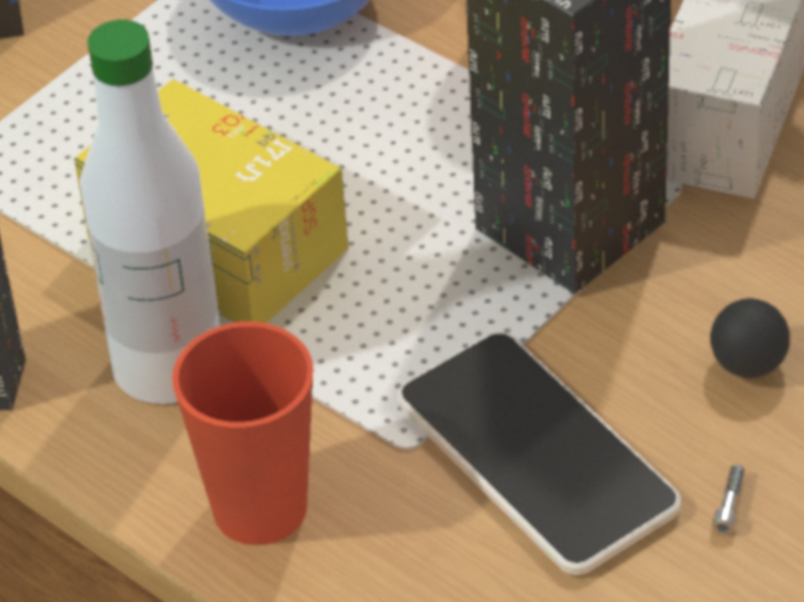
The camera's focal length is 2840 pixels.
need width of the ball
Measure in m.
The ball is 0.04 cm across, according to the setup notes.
I think there's been a mix-up: it looks like 0.04 m, not 0.04 cm.
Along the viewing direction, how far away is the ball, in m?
1.48 m
